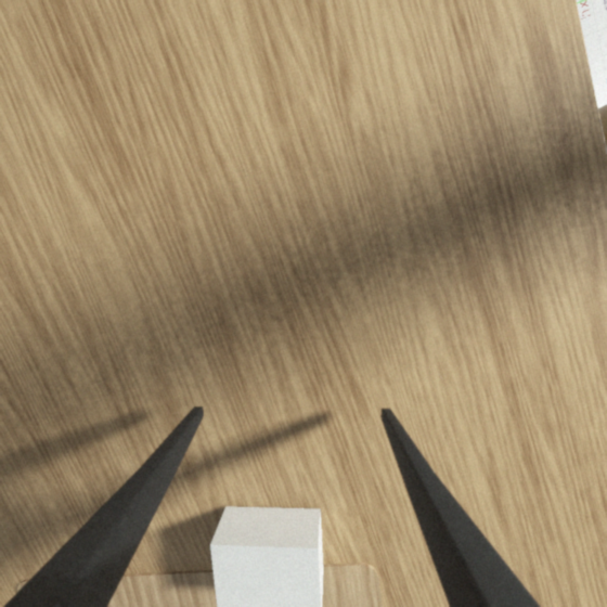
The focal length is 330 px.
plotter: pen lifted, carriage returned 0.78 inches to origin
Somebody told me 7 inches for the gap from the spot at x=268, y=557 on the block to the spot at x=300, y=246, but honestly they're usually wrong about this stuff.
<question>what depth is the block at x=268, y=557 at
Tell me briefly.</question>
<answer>Looks like 6 inches.</answer>
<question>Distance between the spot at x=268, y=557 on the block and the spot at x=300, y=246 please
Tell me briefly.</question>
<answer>Roughly 5 inches in a straight line.</answer>
